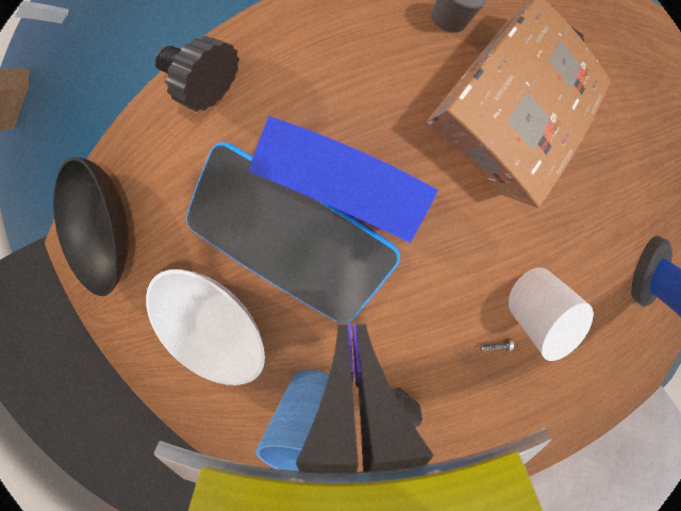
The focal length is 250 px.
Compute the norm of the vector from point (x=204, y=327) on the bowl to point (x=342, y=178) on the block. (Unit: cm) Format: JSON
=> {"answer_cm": 19.3}
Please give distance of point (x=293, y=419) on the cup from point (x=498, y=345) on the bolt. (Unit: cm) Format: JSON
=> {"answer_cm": 18.4}
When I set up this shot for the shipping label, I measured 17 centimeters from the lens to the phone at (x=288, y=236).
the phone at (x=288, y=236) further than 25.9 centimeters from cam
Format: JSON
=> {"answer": false}
